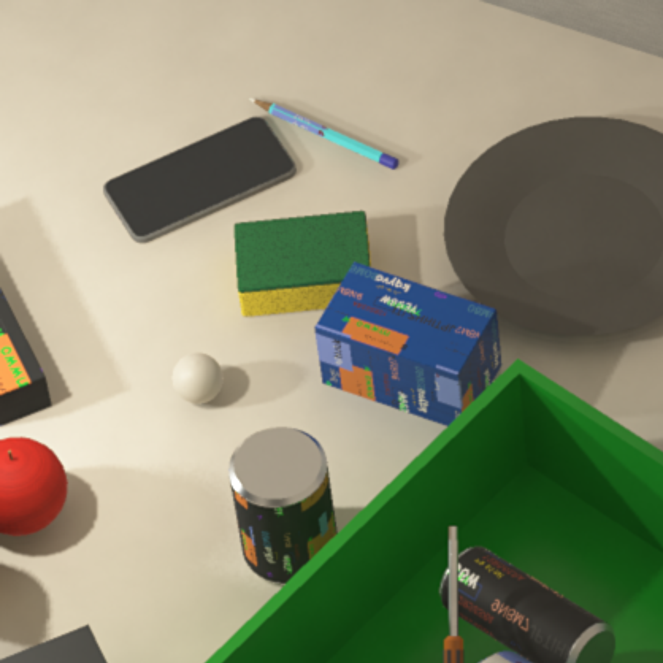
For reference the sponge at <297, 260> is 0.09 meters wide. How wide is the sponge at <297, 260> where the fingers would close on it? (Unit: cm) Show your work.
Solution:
Actual span = 9.0 cm (your figure)
There's nothing to calculate: the width is 9.0 cm.
